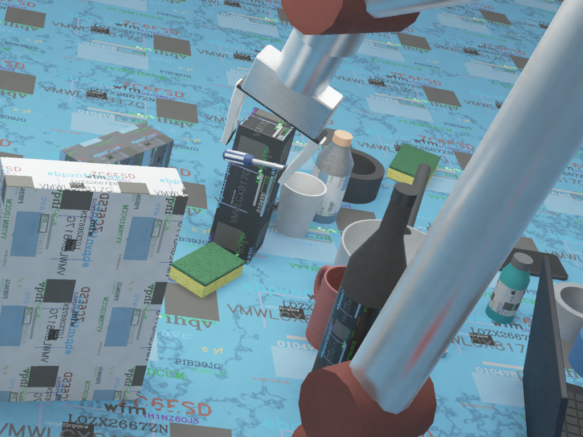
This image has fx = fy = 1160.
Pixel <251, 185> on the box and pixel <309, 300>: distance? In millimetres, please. Approximately 186mm.
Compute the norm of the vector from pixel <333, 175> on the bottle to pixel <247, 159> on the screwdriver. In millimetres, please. Roughly 420mm in a straight line.
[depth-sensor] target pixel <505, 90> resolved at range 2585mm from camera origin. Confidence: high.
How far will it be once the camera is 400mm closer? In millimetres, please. It works out to 2185mm.
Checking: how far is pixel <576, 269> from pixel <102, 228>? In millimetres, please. I get 992mm.
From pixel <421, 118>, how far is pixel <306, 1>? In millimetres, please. 1176mm
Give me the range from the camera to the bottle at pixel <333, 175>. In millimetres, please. The camera is 1828mm from the bottle at pixel <333, 175>.
